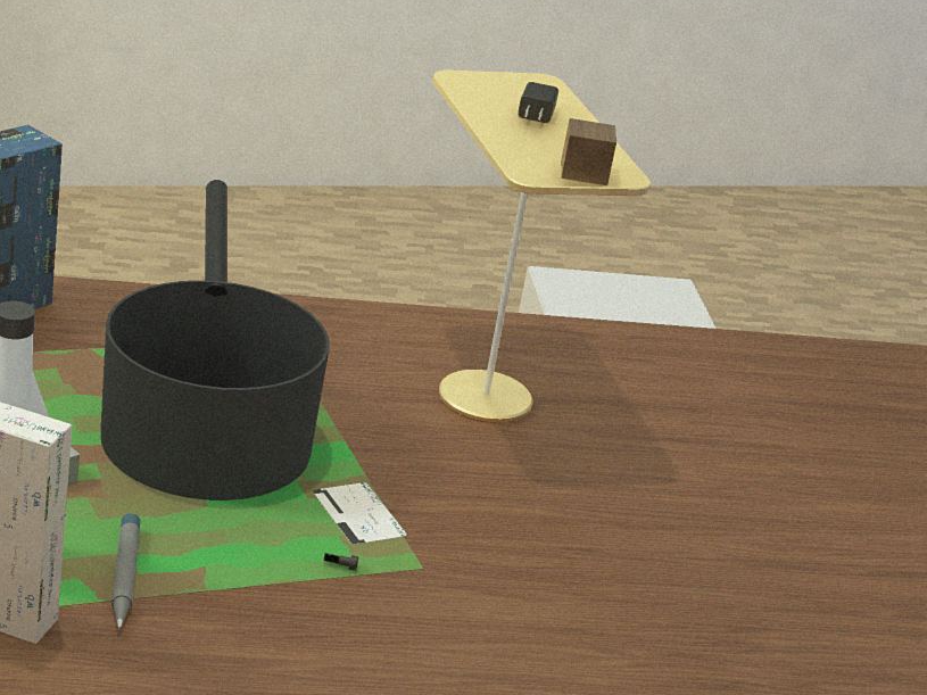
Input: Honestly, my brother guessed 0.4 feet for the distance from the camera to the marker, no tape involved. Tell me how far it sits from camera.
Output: 5.1 feet
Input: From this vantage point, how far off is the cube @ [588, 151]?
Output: 5.4 feet
